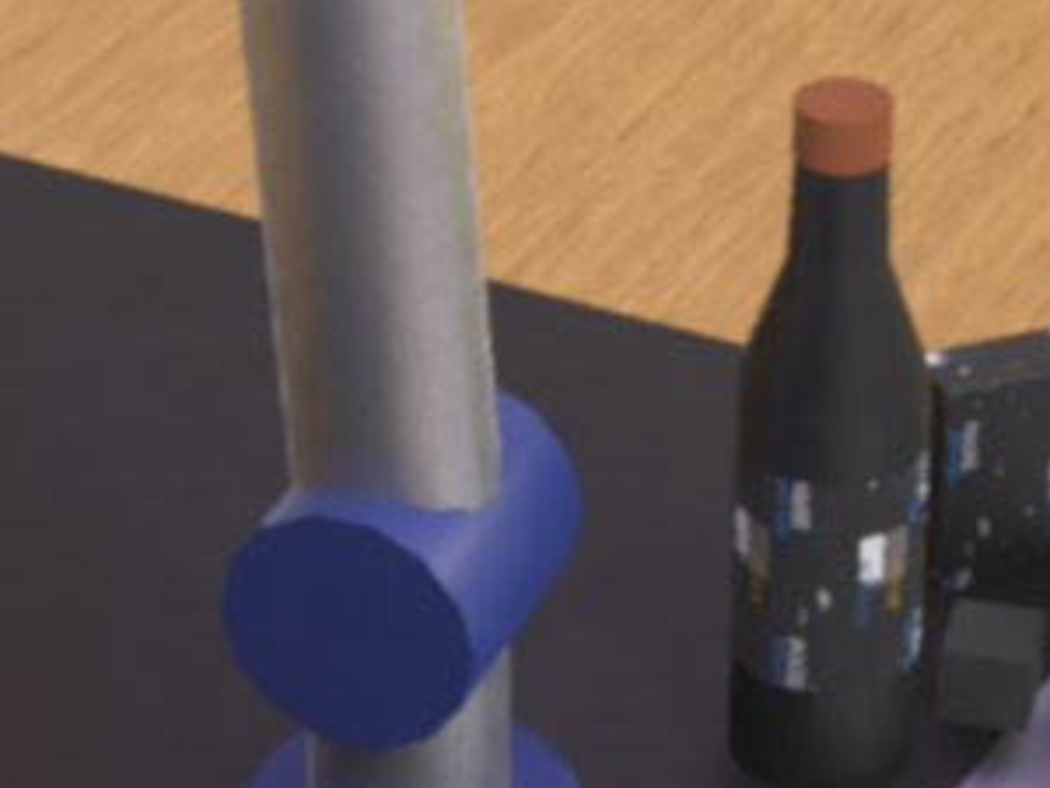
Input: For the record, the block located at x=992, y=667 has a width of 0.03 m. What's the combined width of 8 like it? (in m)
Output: 0.24 m.
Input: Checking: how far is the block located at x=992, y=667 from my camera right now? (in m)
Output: 1.24 m.
